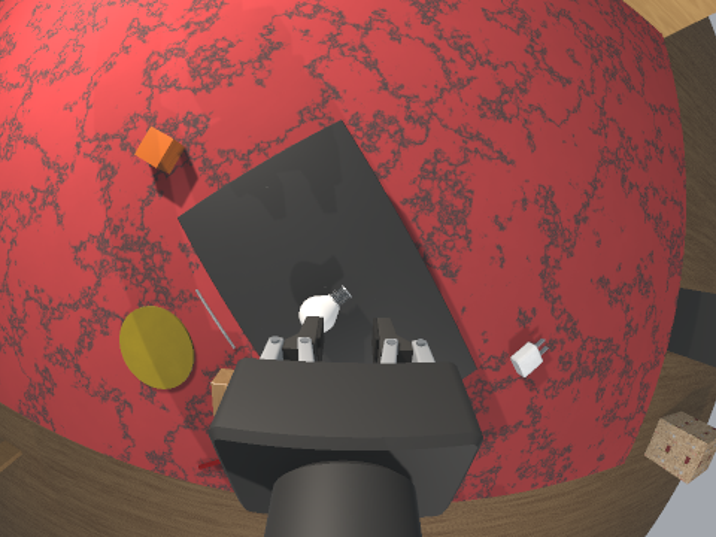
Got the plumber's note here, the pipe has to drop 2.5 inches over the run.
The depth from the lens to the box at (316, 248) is 9.7 inches.
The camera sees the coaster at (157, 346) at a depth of 11.4 inches.
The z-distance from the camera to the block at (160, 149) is 9.8 inches.
